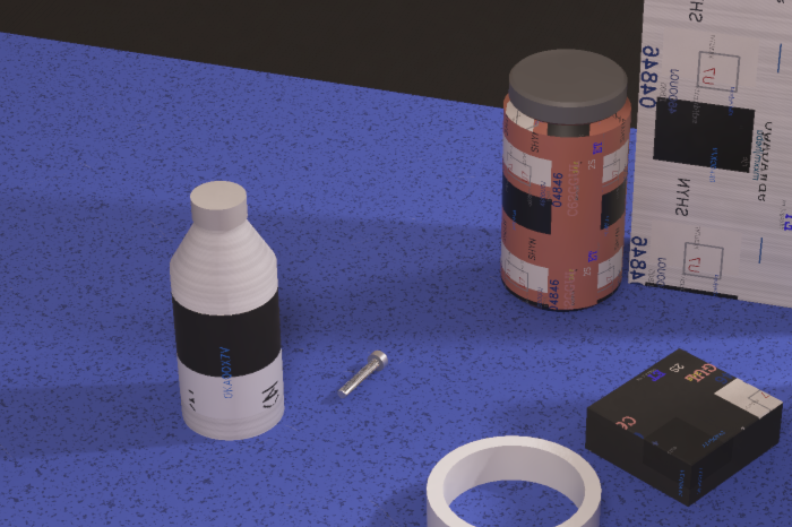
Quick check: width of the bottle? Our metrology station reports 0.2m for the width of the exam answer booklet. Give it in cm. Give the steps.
Depth ≈ 124.6 cm
Endpoints: (173, 313), (278, 307)
Size in the image = √((278 - 173)² + (313 - 307)²) = 105 px
Focal length ≈ 2270 px
Actual size = depth × size in the image / focal length = 124.6 × 105 / 2270 = 5.8 cm
